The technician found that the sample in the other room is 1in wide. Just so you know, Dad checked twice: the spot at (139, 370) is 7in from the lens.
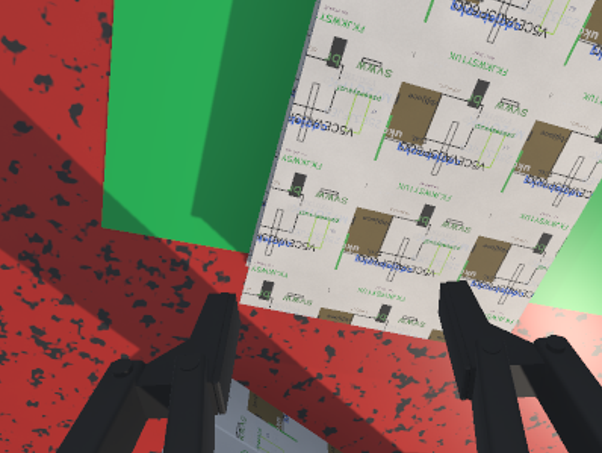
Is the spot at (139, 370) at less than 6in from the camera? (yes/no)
No.
